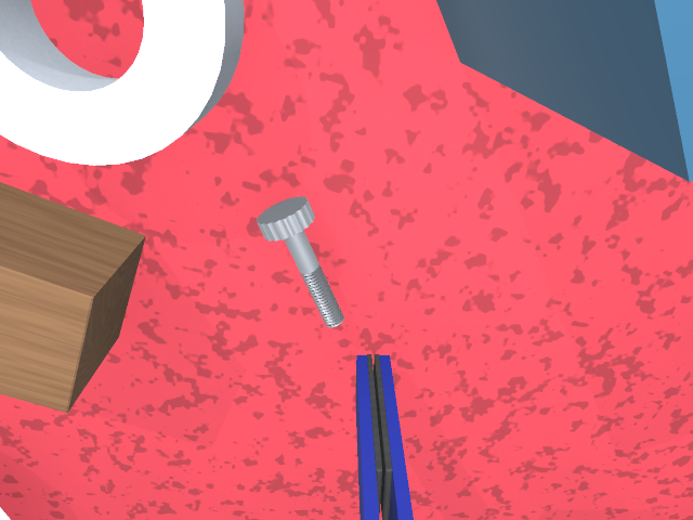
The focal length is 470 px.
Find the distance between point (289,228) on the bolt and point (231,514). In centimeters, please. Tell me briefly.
The distance from point (289,228) on the bolt to point (231,514) is 14 cm.
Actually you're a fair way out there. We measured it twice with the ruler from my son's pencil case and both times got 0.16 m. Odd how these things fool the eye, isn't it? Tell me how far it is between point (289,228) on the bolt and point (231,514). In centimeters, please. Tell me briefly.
As the crow flies, point (289,228) on the bolt to point (231,514) is 16 cm.
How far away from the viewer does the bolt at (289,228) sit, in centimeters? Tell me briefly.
The bolt at (289,228) sits 13.4 cm from the camera.
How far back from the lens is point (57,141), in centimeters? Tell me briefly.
The camera is separated from point (57,141) by 11.6 cm.
